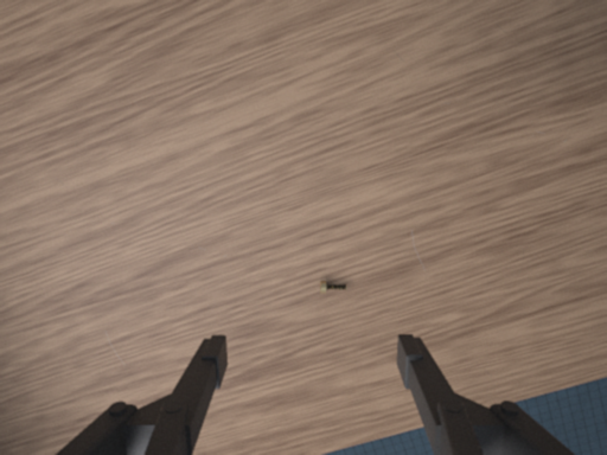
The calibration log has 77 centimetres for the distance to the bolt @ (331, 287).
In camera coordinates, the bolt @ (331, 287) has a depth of 77 centimetres.
